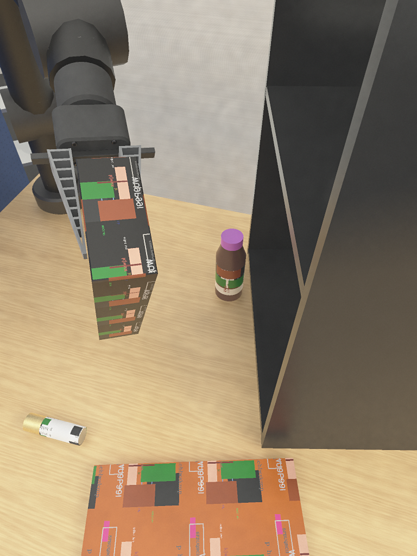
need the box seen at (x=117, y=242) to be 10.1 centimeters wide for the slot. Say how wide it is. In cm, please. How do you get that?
Distance from the camera ≈ 24.4 cm
Opposite edges: (87, 249), (151, 241)
Span in the image = √((151 − 87)² + (249 − 241)²) = 64 px
Focal length ≈ 400 px
Physical span = distance from the camera × span in the image / focal length = 24.4 × 64 / 400 = 3.9 cm
